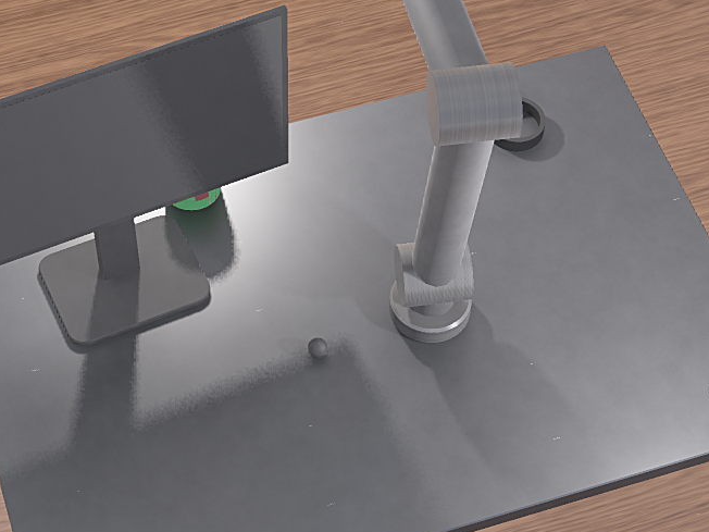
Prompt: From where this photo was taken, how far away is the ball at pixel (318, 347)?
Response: 269 centimetres

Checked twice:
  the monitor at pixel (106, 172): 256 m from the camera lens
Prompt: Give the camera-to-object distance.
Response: That 256 m doesn't fit this picture. I'd estimate 256 centimetres.

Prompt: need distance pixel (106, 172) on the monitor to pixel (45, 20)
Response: 178 centimetres

